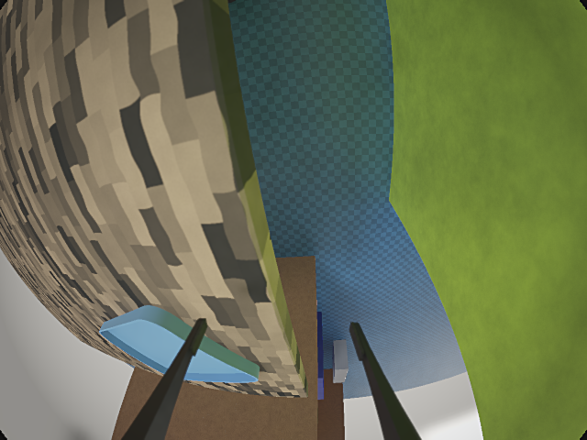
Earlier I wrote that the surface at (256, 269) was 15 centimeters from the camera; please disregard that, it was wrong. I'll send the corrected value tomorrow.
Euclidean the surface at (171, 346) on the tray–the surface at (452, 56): 67.3 centimeters.
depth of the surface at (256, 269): 12.2 centimeters.
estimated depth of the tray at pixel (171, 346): 20.8 centimeters.
